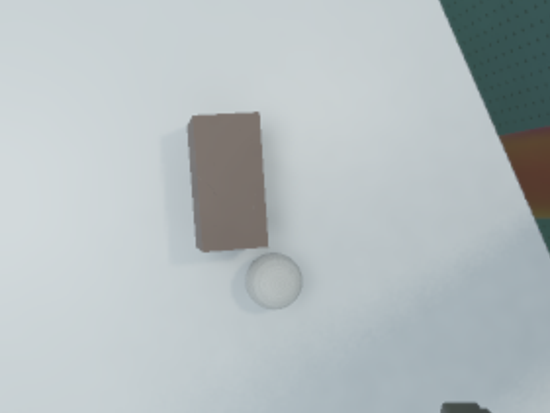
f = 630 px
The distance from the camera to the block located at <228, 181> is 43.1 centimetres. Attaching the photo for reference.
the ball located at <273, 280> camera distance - 45.2 centimetres
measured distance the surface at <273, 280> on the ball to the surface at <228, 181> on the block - 8 centimetres
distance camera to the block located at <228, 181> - 43.1 centimetres
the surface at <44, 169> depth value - 45.9 centimetres
